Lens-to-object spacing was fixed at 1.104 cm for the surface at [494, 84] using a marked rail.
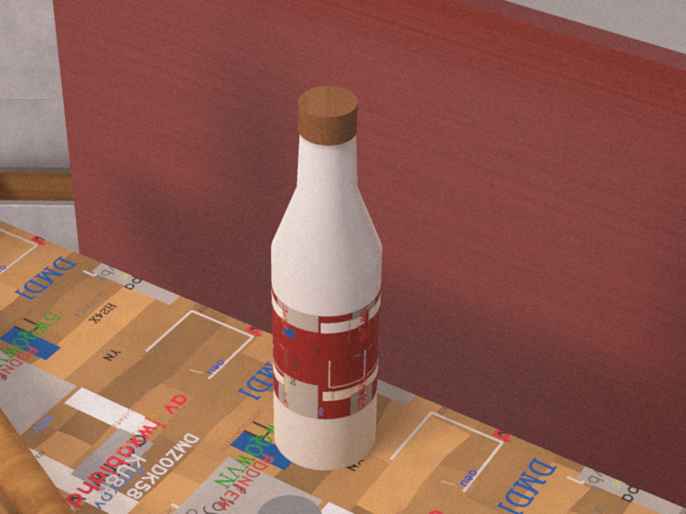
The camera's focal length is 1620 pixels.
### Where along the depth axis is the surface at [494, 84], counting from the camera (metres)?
I think there's been a mix-up: it looks like 1.104 m, not 1.104 cm.

